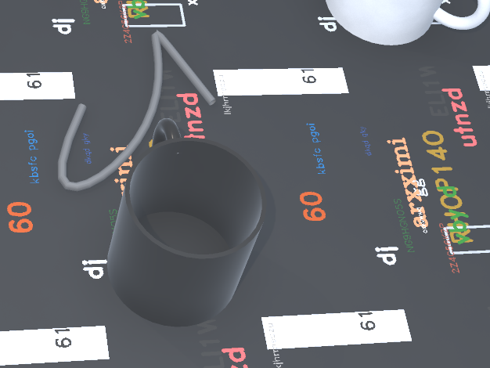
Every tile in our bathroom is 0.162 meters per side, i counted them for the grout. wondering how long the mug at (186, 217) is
Roughly 0.129 meters.
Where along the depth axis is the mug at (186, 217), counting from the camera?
Roughly 1.004 meters.
